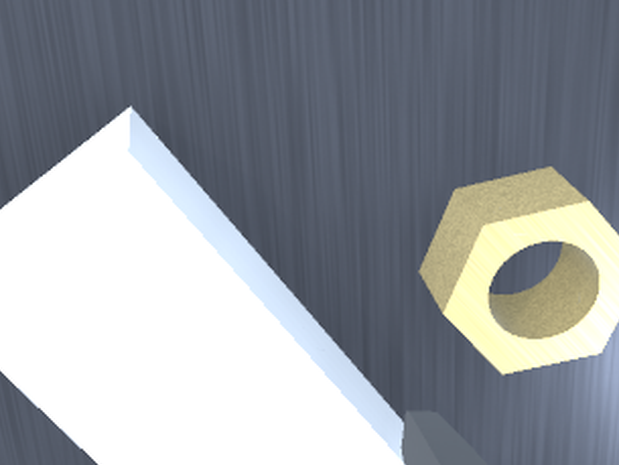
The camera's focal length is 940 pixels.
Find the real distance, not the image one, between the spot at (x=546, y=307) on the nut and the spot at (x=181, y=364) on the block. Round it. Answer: Approximately 3 inches
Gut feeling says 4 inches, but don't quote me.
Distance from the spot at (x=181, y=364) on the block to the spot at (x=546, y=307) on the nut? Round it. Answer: Approximately 3 inches
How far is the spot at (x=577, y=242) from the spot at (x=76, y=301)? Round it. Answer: Approximately 4 inches
